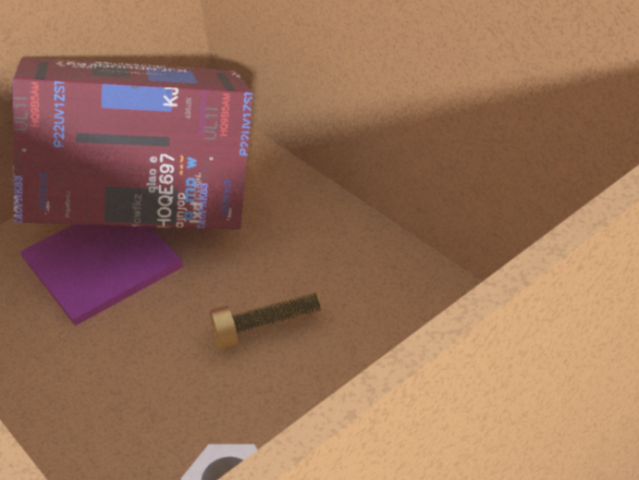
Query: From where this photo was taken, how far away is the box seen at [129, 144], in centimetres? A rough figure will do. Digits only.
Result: 53
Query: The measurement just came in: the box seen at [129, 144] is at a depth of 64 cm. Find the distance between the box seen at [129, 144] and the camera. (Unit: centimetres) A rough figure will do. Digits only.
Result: 64
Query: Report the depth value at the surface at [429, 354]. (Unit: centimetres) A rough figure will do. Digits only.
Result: 29
